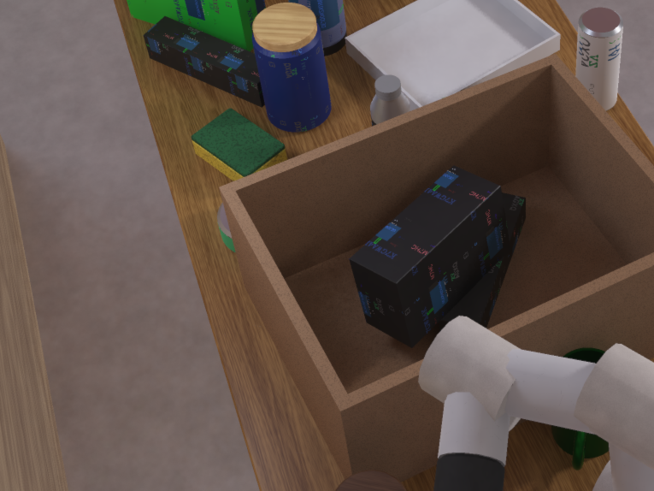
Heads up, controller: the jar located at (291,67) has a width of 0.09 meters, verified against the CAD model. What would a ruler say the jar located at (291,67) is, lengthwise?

0.19 meters

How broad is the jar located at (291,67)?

0.09 meters

